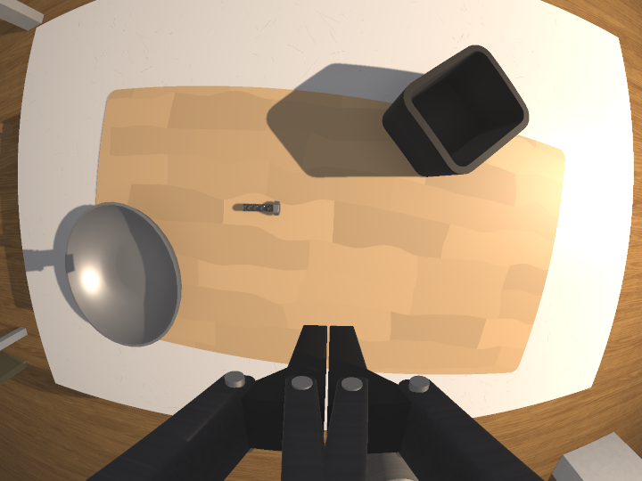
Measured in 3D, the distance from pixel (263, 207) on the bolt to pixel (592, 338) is 519 mm.
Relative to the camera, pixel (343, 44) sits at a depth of 289 mm.
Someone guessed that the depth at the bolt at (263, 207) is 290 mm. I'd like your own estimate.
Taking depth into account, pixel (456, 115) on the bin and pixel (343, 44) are 142 mm apart.
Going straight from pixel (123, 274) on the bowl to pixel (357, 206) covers 284 mm.
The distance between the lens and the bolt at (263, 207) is 308 mm.
